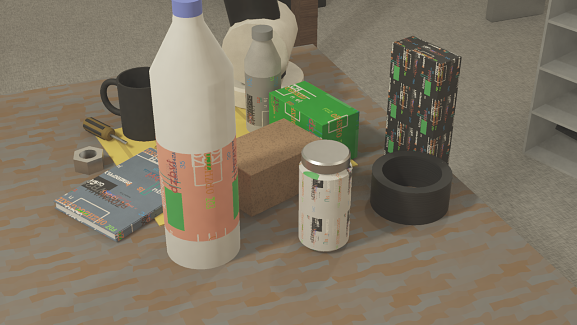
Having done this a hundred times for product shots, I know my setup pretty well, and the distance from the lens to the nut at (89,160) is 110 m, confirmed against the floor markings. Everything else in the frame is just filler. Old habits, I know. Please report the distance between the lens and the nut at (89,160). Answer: That 110 m doesn't fit this picture. I'd estimate 109.1 cm.
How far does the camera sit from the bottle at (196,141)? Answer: 83.7 cm
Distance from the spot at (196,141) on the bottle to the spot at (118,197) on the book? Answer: 23.6 cm
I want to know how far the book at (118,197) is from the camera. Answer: 102.7 cm
